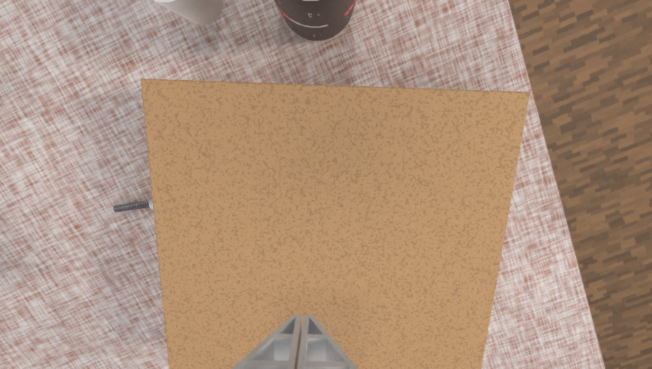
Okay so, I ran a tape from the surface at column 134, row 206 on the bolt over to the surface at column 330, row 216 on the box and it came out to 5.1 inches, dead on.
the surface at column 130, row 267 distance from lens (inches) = 8.9
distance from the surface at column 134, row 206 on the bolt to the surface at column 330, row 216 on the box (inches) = 5.1
